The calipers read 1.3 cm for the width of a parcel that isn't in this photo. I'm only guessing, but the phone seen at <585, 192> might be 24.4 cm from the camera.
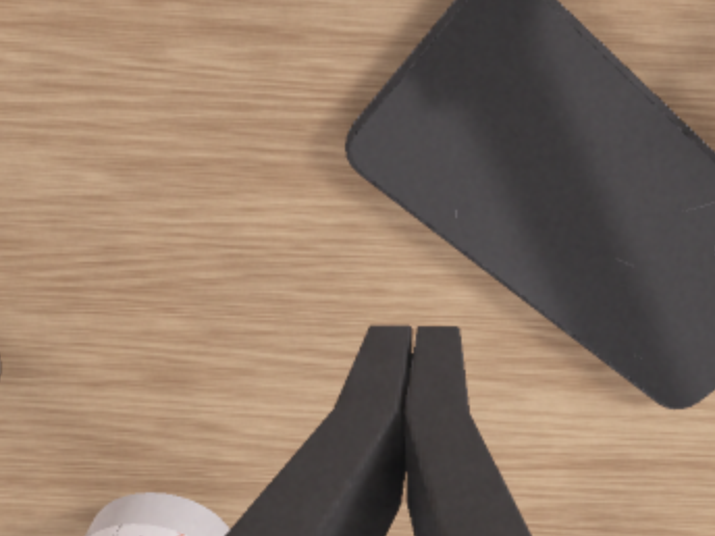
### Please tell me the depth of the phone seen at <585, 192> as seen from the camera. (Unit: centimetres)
20.6 cm.

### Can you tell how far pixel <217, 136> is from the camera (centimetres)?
22.1 cm.

